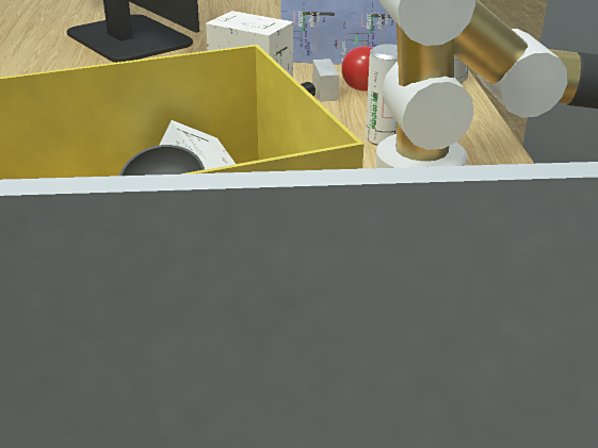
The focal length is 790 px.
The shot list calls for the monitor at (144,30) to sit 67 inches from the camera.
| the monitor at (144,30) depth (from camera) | 60.1 inches. |
